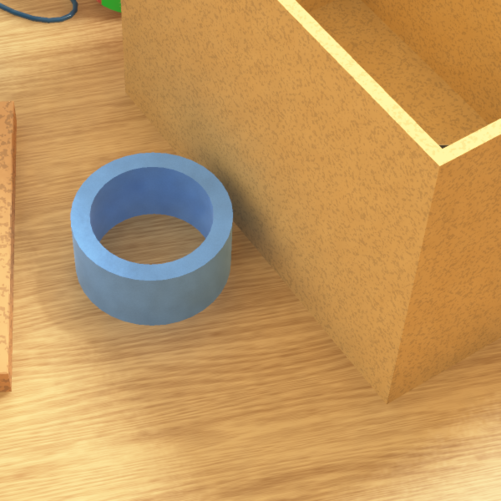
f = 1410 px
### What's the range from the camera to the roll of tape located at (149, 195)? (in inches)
35.9 in

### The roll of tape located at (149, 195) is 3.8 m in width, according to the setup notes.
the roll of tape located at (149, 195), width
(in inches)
That 3.8 m doesn't fit this picture. I'd estimate 3.8 in.

